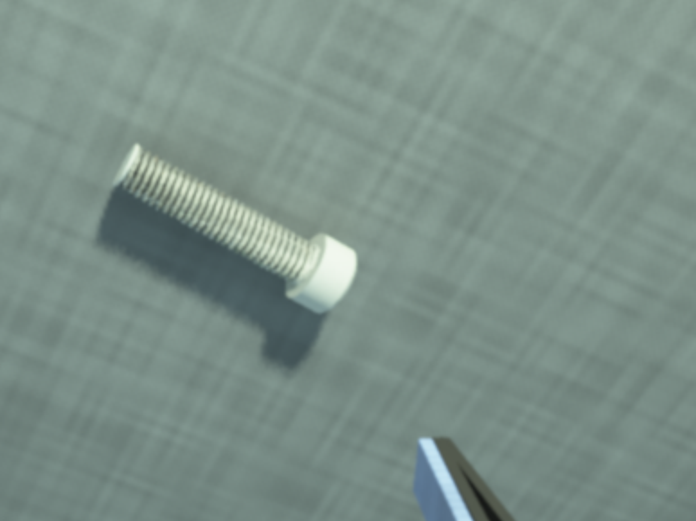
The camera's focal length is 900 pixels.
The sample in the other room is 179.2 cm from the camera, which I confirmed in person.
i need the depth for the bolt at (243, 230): ~22.1 cm
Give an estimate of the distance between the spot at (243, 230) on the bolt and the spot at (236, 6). ~5.4 cm
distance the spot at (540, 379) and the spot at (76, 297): ~13.3 cm
